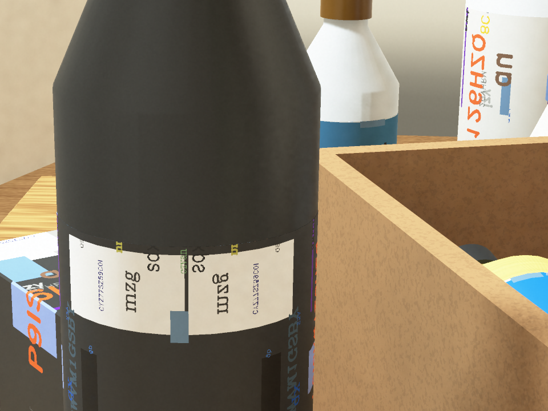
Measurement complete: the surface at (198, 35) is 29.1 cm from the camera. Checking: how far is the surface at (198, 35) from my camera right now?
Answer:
Using the given value, 29.1 cm.
